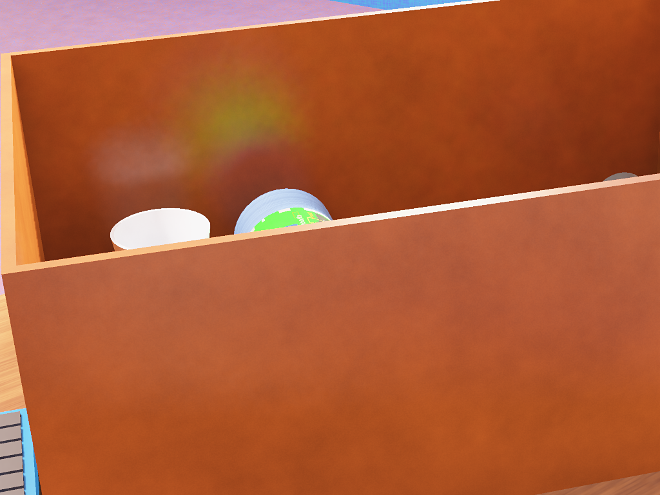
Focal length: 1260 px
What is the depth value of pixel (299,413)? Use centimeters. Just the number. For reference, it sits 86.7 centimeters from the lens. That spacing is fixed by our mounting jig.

86.7

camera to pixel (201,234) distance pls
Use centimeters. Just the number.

119.8

